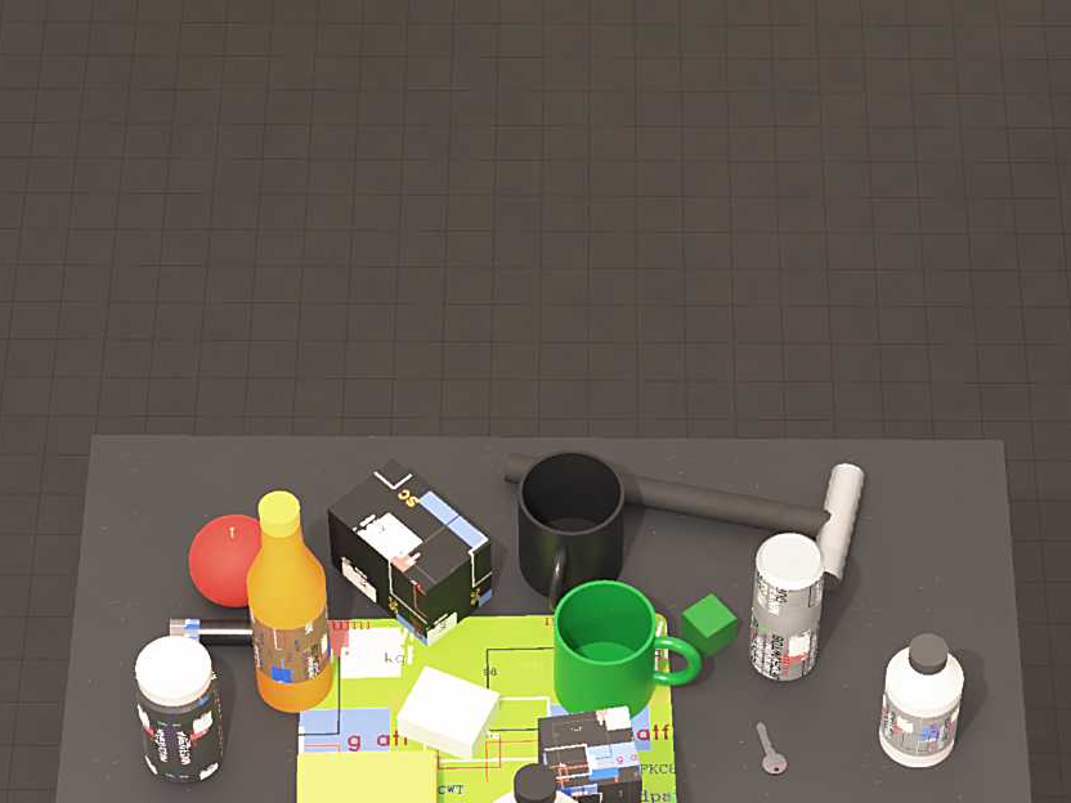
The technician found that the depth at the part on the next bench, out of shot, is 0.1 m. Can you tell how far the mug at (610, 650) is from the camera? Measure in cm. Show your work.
Real span ≈ 10.2 cm
Endpoints: (560, 702), (654, 613)
Apparent span = √((654 − 560)² + (702 − 613)²) = 129 px
Focal length ≈ 3880 px
Depth = focal length × real span ÷ apparent span = 3880 × 10.2 ÷ 129 = 306.8 cm
